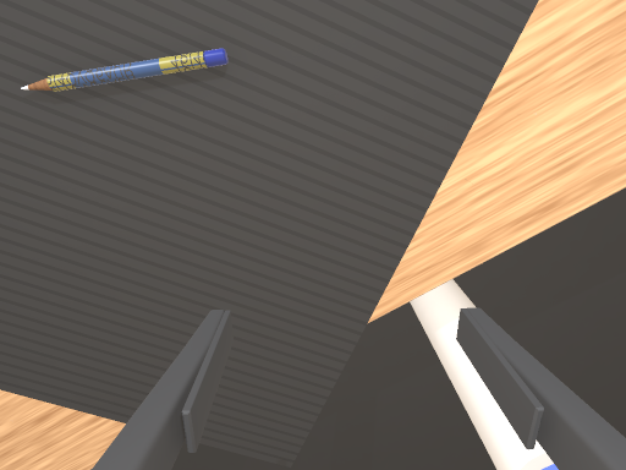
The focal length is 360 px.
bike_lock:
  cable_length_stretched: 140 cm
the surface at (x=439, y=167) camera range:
26 cm.
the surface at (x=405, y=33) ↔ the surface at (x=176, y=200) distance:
19 cm.
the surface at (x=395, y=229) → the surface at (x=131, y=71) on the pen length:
21 cm.
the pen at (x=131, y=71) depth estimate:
23 cm.
